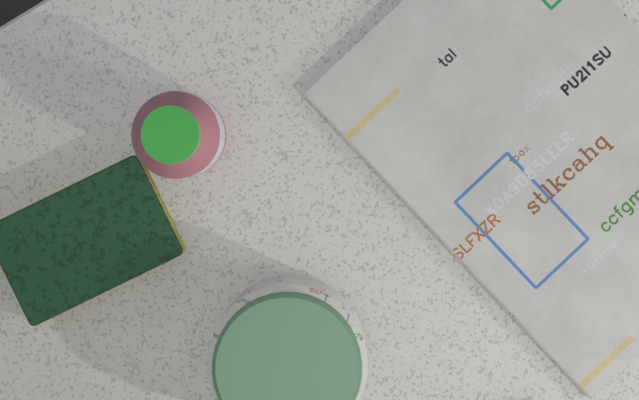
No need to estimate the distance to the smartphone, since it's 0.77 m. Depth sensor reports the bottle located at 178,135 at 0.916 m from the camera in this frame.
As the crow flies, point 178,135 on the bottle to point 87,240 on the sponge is 0.112 m.
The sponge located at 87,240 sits 0.994 m from the camera.
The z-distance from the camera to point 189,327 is 1.023 m.
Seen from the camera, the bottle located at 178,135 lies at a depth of 0.916 m.
